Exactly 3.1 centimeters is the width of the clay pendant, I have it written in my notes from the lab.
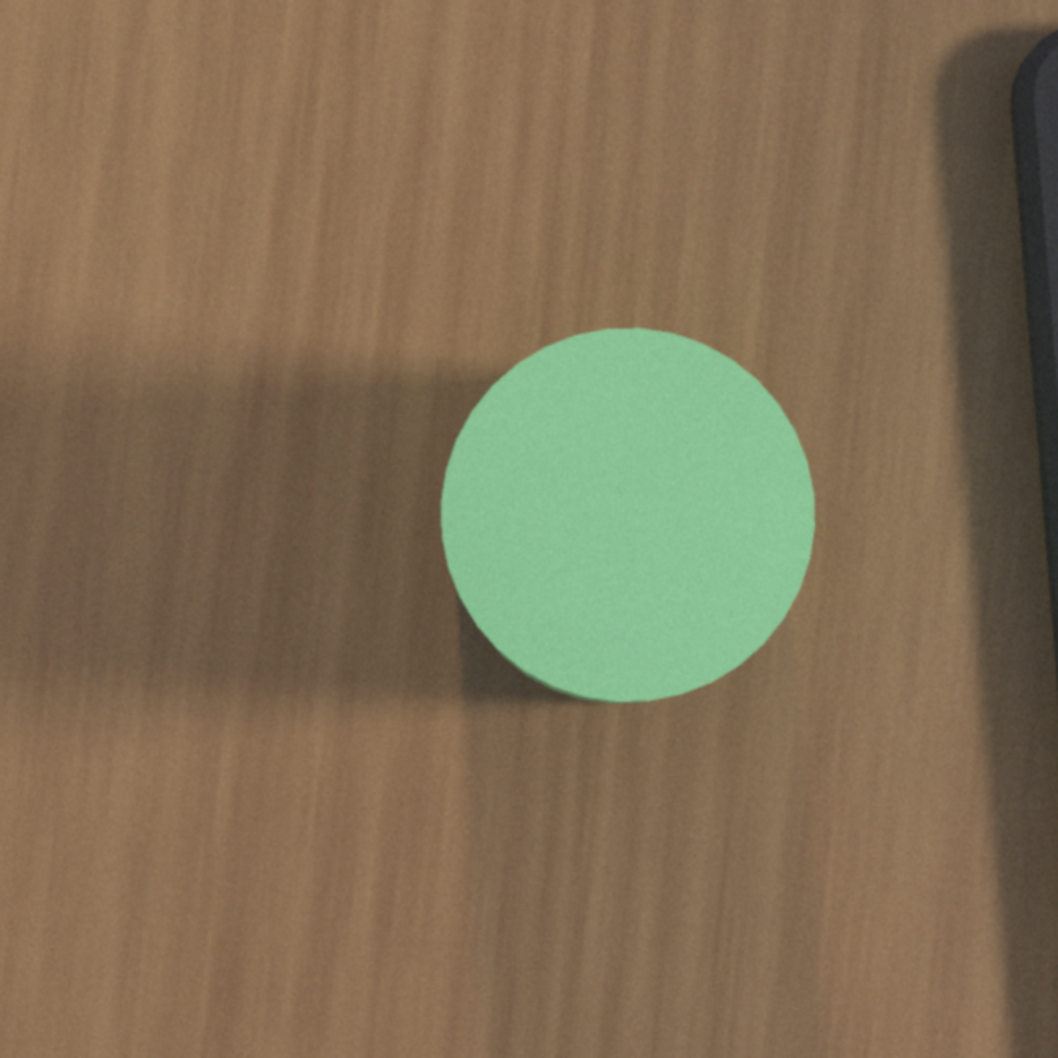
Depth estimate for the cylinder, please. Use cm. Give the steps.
Physical size ≈ 4.0 cm
Endpoints: (446, 551), (809, 478)
Size in the image = √((809 - 446)² + (551 - 478)²) = 370 px
Focal length ≈ 5160 px
Distance = focal length · physical size / size in the image = 5160 · 4.0 / 370 = 55.8 cm
